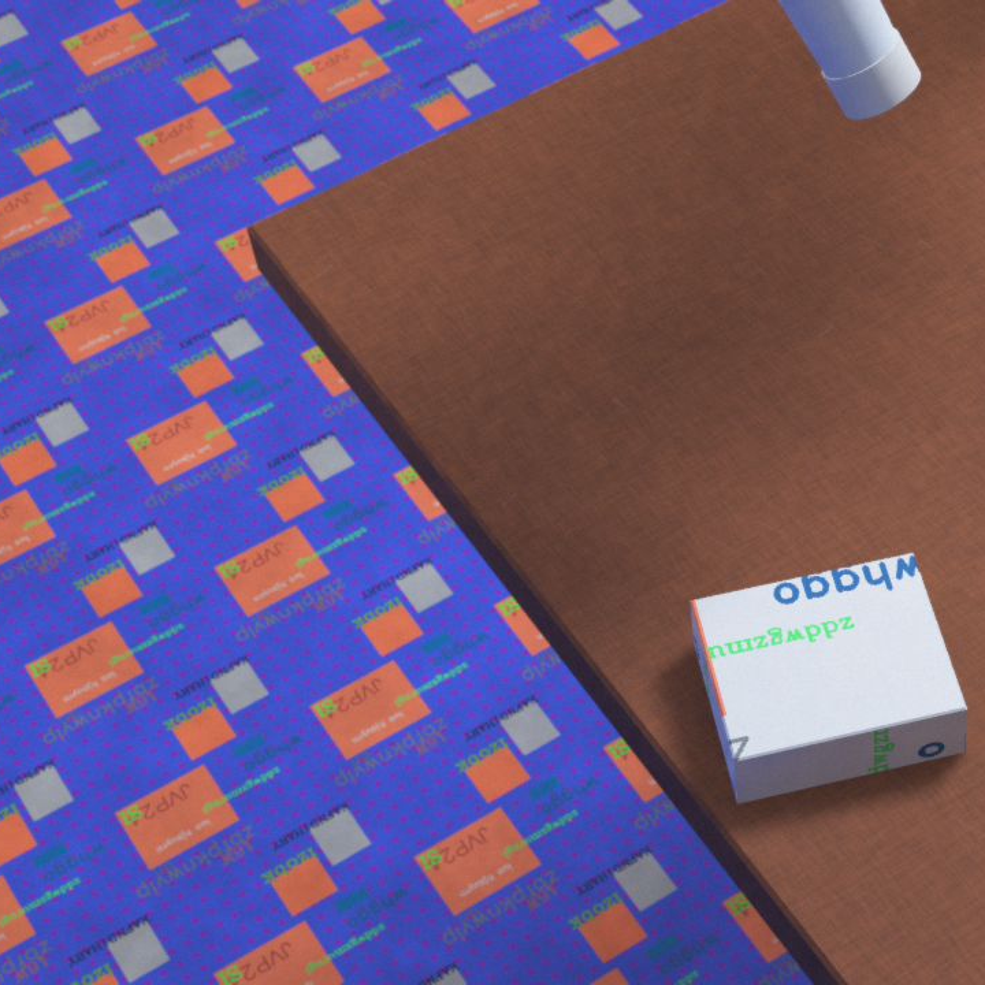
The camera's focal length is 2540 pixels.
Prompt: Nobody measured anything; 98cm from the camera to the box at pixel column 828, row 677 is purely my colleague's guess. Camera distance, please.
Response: 91.6cm

